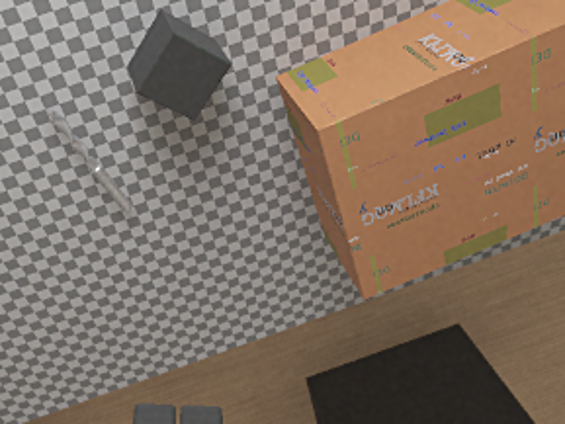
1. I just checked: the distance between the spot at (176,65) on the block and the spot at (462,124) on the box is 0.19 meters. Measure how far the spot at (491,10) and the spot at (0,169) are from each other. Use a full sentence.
As the crow flies, the spot at (491,10) to the spot at (0,169) is 0.353 meters.
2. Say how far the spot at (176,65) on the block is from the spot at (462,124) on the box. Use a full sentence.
In the real scene, the spot at (176,65) on the block and the spot at (462,124) on the box are separated by 0.19 meters, point to point.
